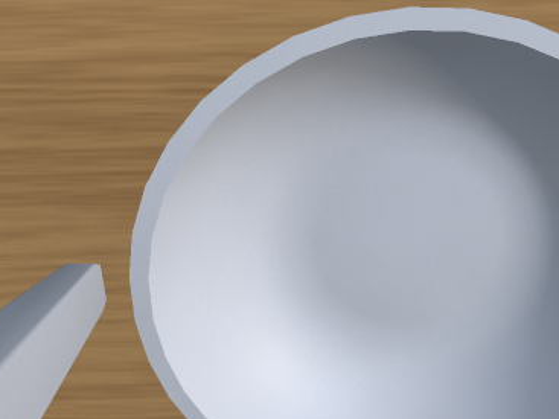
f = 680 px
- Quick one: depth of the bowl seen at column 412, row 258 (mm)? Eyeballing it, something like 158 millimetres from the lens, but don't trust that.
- 128 millimetres.
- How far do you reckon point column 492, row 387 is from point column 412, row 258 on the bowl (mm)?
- 31 millimetres.
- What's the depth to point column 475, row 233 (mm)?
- 125 millimetres.
